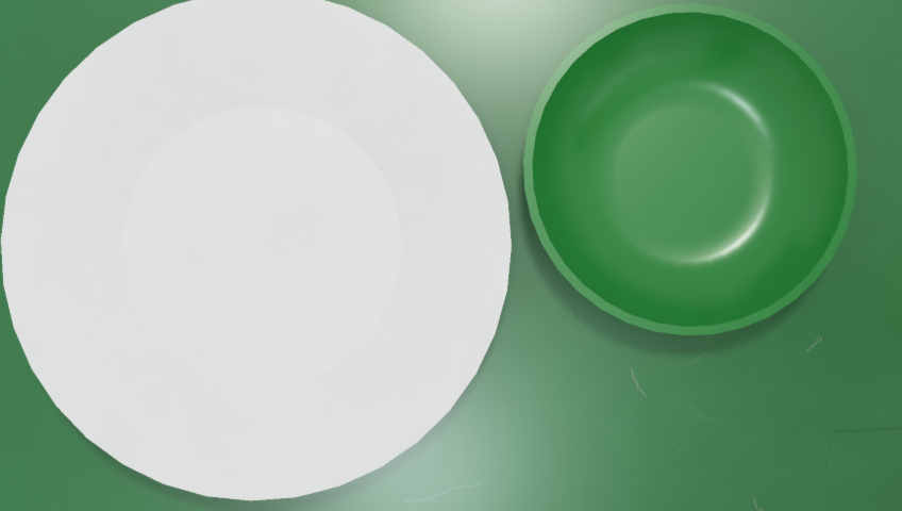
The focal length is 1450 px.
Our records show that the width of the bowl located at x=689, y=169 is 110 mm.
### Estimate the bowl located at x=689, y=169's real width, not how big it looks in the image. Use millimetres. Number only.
110

